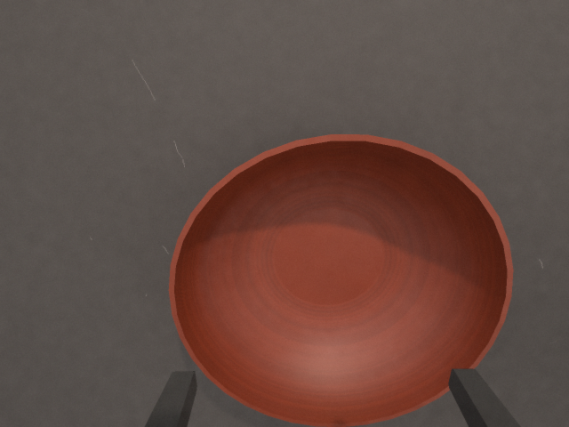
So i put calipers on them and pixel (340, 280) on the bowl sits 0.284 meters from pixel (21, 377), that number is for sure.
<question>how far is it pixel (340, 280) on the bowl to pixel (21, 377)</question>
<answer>It's 0.284 meters.</answer>
